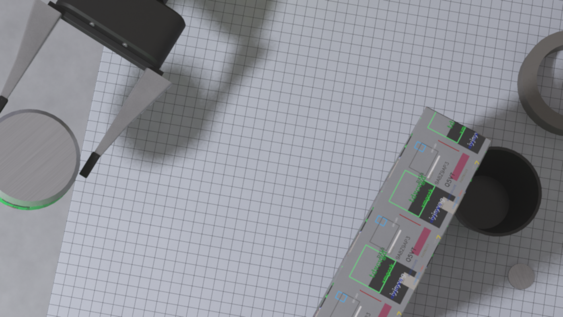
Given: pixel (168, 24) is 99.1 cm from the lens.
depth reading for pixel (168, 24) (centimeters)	99.1
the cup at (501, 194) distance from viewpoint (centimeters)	108.9
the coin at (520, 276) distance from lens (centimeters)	107.6
